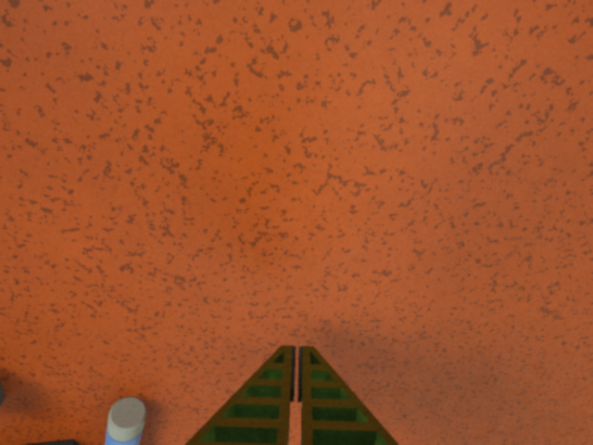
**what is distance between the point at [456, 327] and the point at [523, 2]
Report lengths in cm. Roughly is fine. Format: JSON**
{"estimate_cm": 12}

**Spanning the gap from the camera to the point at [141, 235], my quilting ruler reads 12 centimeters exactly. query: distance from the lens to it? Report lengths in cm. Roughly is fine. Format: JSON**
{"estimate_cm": 12}

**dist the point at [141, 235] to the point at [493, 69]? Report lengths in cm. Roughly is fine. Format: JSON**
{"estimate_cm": 11}

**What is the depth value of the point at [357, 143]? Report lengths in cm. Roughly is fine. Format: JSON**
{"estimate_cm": 10}

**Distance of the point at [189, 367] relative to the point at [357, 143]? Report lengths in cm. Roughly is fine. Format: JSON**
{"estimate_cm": 12}

